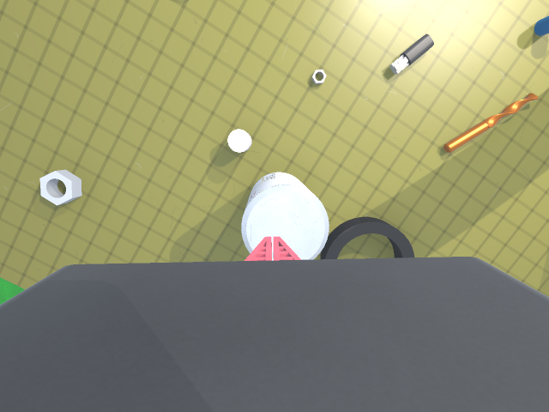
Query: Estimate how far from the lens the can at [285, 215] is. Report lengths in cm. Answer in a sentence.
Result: The camera sees the can at [285, 215] at a depth of 21.5 cm.
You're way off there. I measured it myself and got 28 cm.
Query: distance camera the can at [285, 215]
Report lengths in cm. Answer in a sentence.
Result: The camera is separated from the can at [285, 215] by 28 cm.
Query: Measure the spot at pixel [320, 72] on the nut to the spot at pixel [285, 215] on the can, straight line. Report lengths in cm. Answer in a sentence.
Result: The 3D distance between the spot at pixel [320, 72] on the nut and the spot at pixel [285, 215] on the can comes to 23.2 cm.
